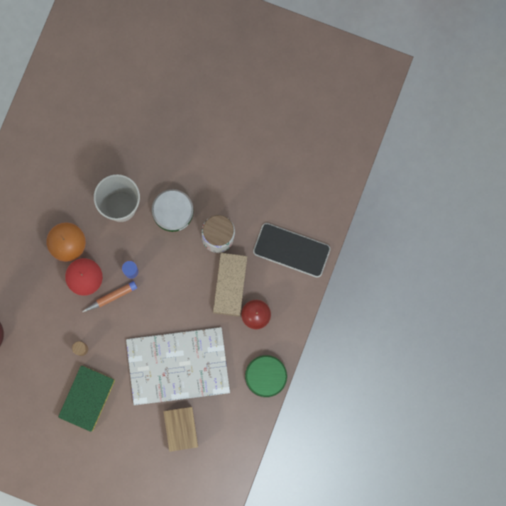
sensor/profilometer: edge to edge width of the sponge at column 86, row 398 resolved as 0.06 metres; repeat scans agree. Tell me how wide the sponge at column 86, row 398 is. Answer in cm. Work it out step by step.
Physical span = 6.0 cm, as given
Answer: 6.0 cm
